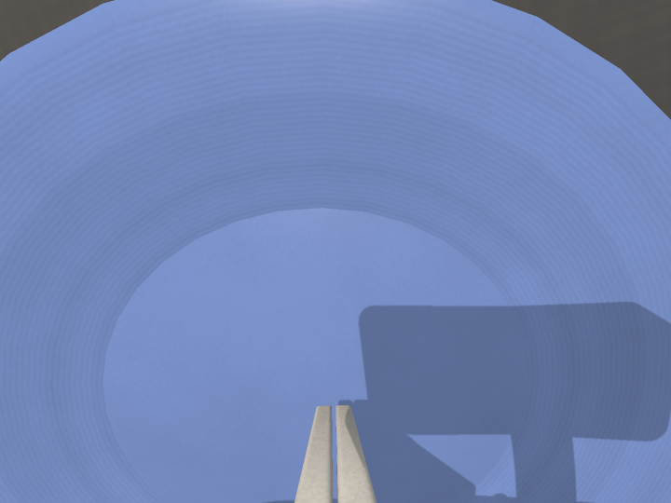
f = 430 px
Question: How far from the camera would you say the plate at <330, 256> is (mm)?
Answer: roughly 104 mm

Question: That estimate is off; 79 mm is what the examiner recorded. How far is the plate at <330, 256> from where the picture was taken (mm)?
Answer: 79 mm

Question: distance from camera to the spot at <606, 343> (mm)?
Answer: roughly 82 mm

